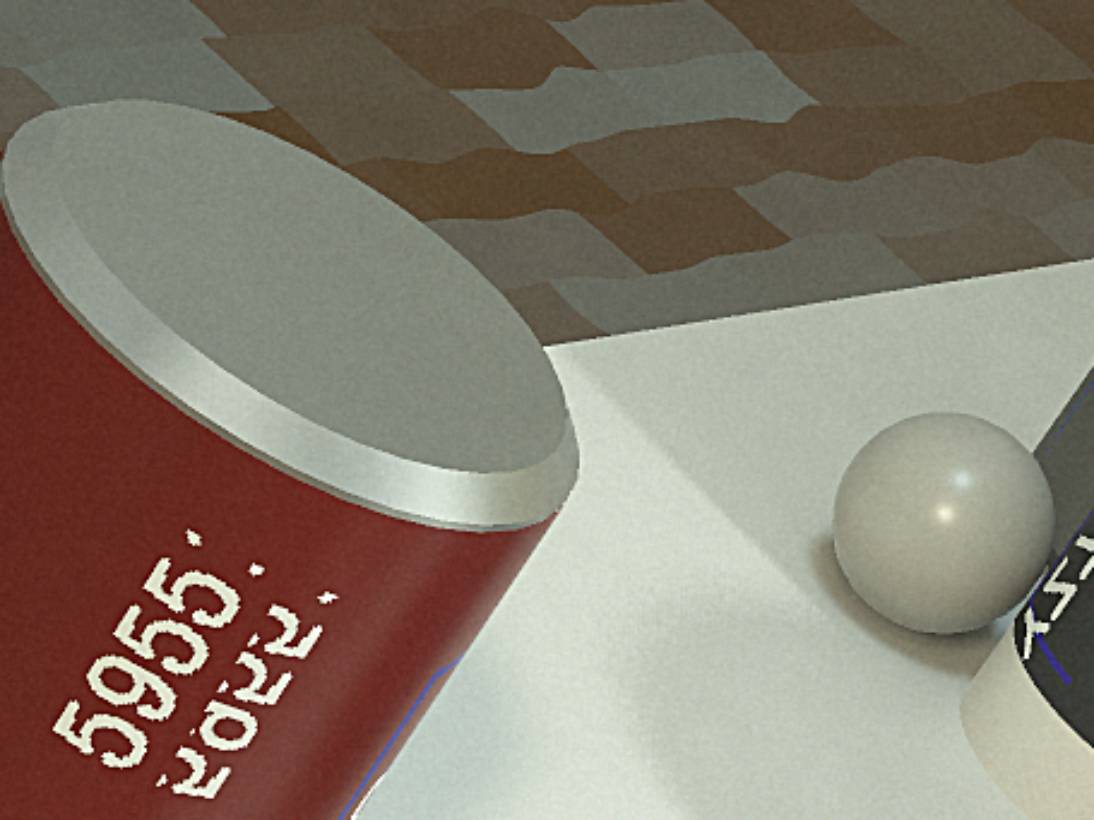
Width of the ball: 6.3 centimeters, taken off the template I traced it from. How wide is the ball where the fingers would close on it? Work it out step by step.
Actual span = 6.3 cm (your figure)
Answer: 6.3 cm
